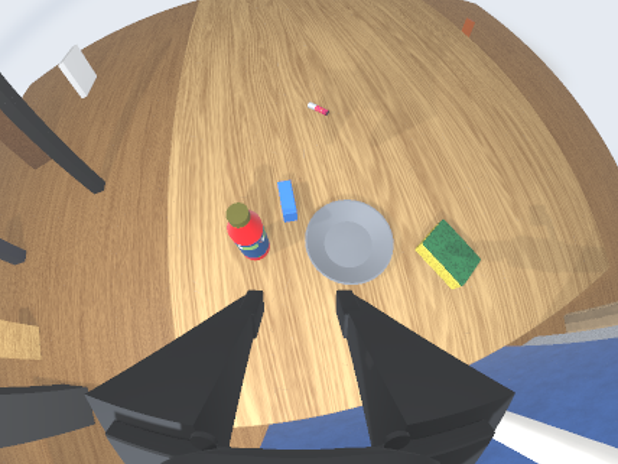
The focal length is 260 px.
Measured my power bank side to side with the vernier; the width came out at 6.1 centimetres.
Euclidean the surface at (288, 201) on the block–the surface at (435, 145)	37.1 centimetres
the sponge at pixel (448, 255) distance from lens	40.3 centimetres
